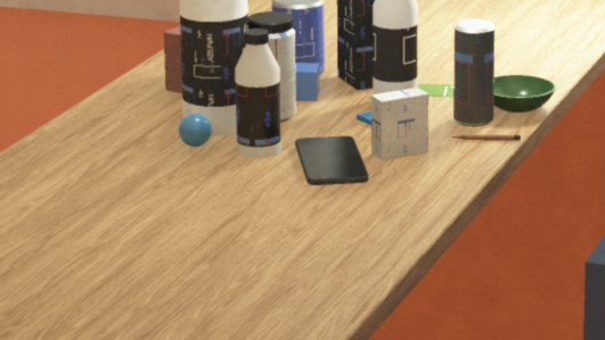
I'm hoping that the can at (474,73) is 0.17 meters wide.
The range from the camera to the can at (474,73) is 2.78 meters.
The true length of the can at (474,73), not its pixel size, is 0.14 meters.
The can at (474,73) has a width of 0.05 meters.
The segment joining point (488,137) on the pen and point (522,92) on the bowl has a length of 0.18 meters.
